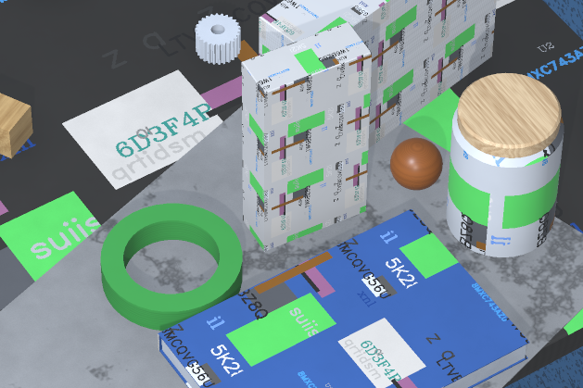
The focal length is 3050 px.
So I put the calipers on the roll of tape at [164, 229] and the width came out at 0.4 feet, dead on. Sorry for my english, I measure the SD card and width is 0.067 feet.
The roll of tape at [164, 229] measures 0.4 feet across.
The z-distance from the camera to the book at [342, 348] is 8.1 feet.
